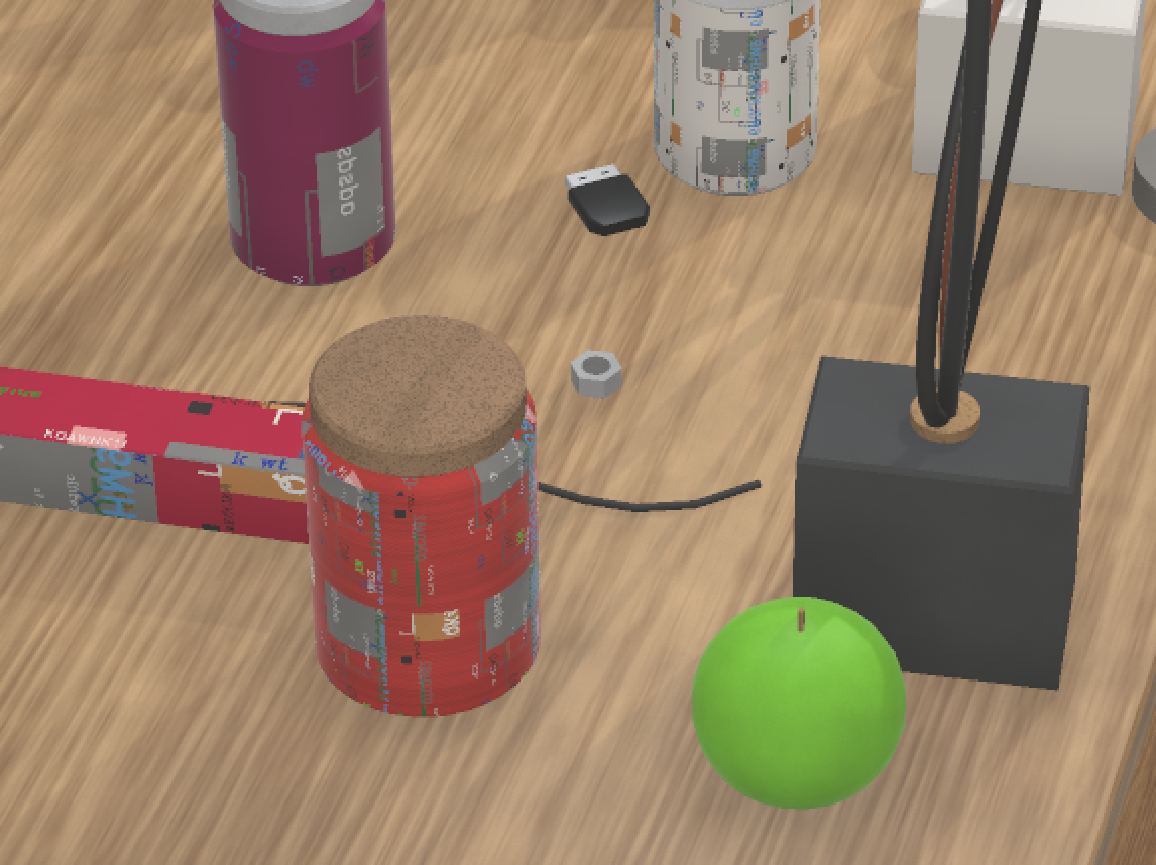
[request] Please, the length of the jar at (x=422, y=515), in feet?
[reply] 0.5ft
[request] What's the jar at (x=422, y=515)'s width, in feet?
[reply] 0.3ft
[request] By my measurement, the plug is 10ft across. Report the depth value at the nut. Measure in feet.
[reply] 6.4ft
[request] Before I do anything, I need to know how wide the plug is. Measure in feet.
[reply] That 10ft doesn't fit this picture. I'd estimate 0.1ft.
